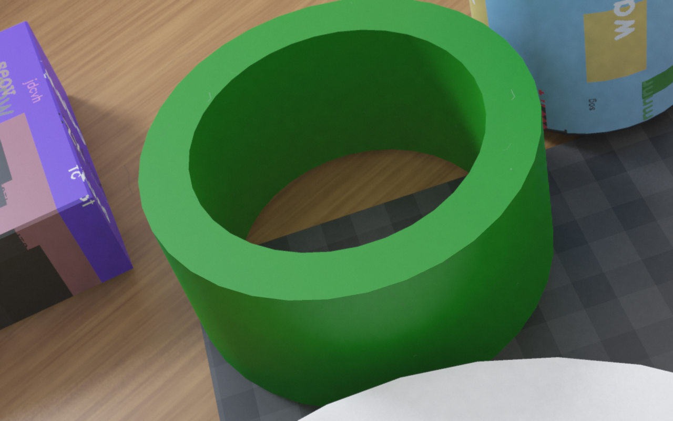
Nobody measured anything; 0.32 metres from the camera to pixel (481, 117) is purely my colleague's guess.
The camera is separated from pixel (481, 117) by 0.288 metres.
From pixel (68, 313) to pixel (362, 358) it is 0.104 metres.
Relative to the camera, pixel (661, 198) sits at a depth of 0.303 metres.
